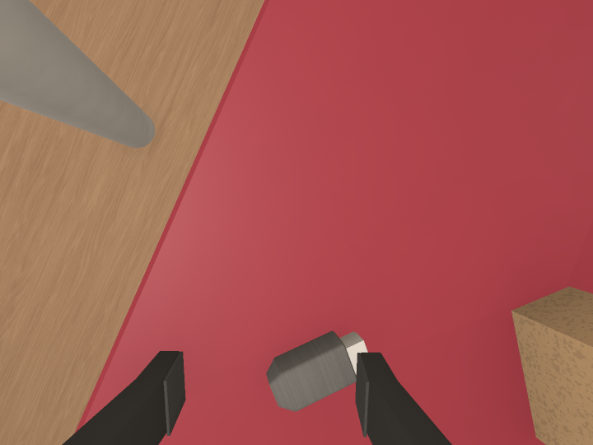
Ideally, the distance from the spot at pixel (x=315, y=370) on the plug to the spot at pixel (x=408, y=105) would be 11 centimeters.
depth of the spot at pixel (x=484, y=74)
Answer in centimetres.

18.3 centimeters.

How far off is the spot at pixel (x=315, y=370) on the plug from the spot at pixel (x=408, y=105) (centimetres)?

12.6 centimeters.

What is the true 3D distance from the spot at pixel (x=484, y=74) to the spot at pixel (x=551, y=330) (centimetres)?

12.5 centimeters.

